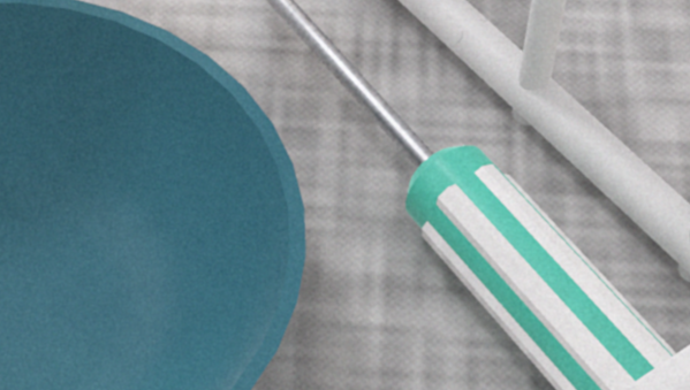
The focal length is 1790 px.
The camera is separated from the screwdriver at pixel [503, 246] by 337 millimetres.
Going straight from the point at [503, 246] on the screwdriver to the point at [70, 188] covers 89 millimetres.
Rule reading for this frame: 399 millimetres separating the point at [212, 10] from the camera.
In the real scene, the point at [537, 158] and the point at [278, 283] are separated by 80 millimetres, point to point.
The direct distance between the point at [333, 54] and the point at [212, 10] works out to 38 millimetres.
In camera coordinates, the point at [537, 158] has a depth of 376 millimetres.
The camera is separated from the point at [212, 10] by 399 millimetres.
